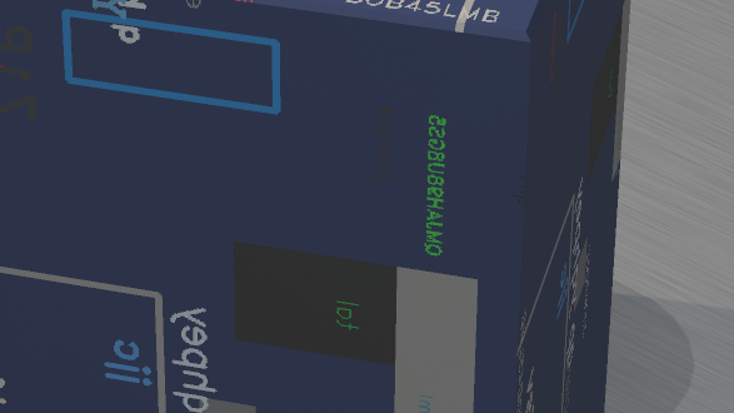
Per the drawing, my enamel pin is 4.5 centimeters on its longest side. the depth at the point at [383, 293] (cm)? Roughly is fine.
It's roughly 41 centimeters from the lens.
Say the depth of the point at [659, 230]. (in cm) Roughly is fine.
Roughly 66 centimeters.
